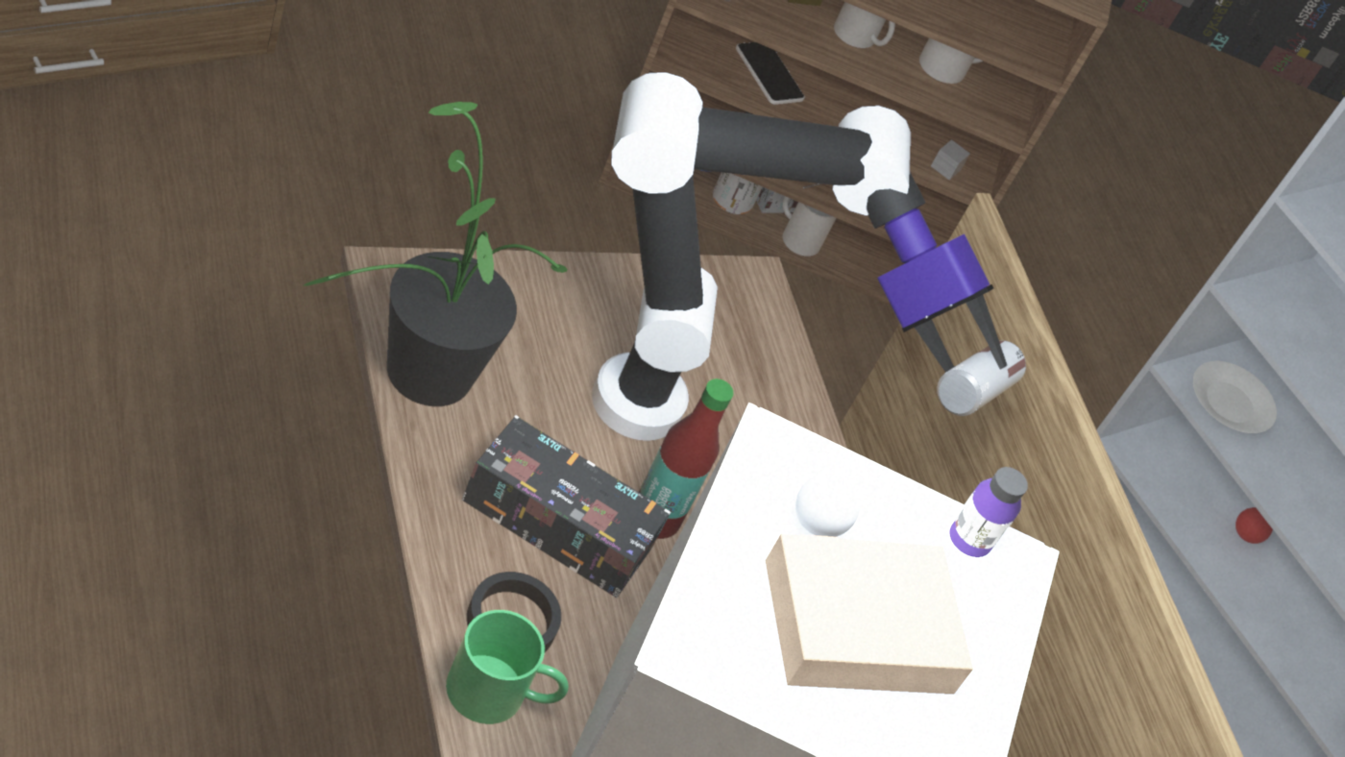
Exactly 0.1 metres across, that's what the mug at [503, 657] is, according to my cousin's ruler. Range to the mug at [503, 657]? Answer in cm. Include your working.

Physical size = 10.0 cm (as stated)
Opposite edges: (446, 684), (544, 648)
Size in pixels = sqrt((544 - 446)^2 + (684 - 648)^2) = 104 px
Focal length ≈ 2000 px
Depth = focal length * physical size / size in pixels = 2000 * 10.0 / 104 = 192.3 cm
